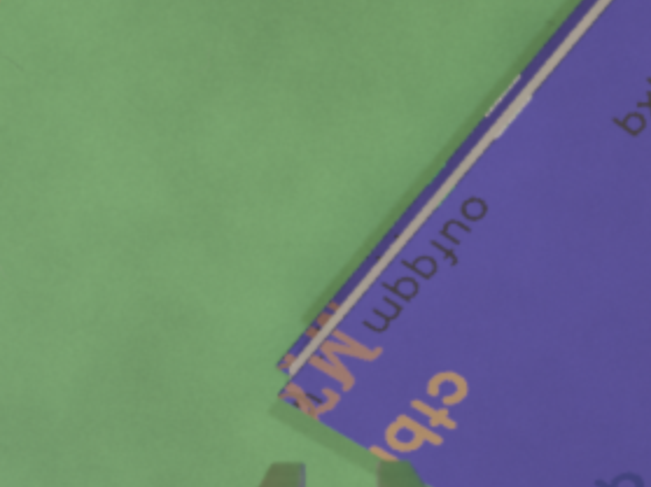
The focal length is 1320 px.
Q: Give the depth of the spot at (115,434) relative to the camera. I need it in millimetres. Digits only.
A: 257
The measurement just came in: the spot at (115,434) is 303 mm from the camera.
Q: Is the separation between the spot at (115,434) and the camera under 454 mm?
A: yes
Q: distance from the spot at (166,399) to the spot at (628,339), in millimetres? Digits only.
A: 103
